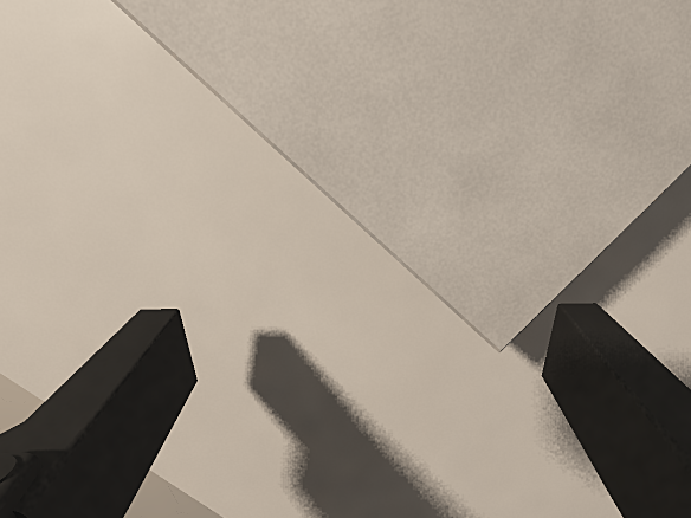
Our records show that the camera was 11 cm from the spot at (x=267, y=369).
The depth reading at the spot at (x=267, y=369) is 11 cm.
